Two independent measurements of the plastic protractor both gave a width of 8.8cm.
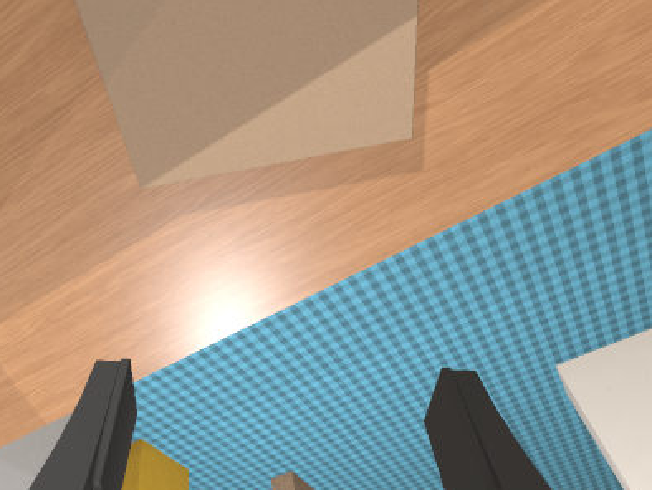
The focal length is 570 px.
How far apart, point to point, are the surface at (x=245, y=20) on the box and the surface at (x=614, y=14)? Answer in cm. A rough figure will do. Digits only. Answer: 28
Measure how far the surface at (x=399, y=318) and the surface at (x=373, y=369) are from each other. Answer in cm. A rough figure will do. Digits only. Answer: 29
